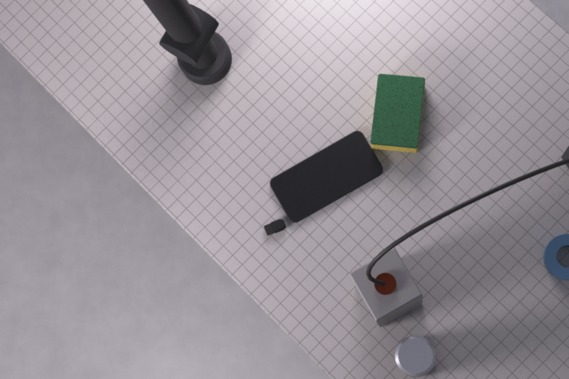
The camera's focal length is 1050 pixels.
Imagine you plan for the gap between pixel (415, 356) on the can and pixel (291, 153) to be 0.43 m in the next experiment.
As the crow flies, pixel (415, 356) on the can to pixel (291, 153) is 0.38 m.
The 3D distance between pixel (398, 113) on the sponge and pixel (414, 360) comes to 0.37 m.
